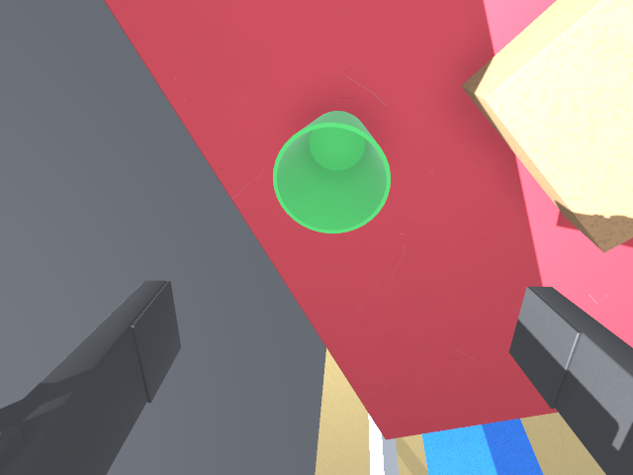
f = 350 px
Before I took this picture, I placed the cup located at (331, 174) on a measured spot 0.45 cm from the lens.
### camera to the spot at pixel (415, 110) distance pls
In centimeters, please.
32.7 cm.

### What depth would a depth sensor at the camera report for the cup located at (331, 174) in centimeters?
It looks closer to 35.4 cm, so I'd double-check that 0.45 cm.

